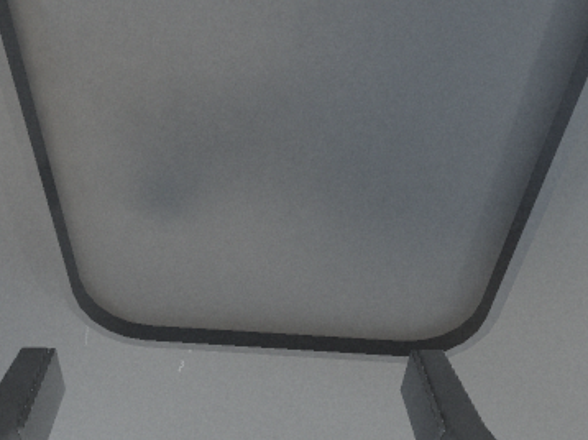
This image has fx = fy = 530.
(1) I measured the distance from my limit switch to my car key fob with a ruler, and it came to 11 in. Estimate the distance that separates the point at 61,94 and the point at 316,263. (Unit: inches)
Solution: 3.5 in.
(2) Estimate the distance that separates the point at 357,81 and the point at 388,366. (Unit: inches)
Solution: 4.6 in.
